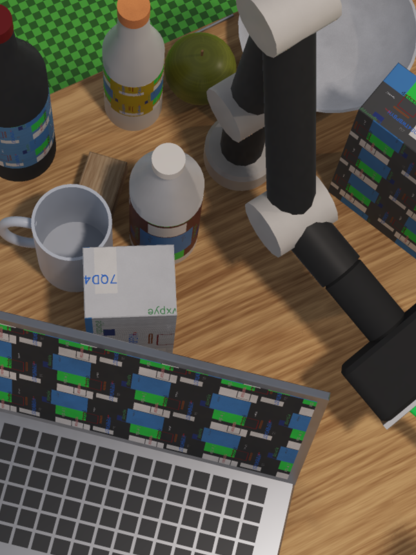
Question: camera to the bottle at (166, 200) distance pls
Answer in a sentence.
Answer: Measured from the camera, the bottle at (166, 200) is 1.39 m away.

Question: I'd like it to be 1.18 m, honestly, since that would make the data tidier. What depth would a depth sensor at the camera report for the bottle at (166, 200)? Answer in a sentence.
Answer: The depth of the bottle at (166, 200) is 1.39 m.

